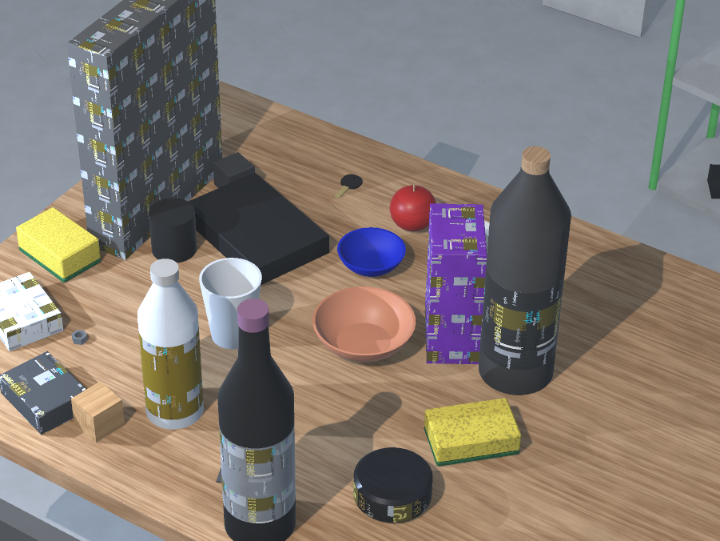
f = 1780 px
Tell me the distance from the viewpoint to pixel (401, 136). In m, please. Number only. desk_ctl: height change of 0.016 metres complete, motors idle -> 3.8
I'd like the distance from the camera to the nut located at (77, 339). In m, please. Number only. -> 2.1
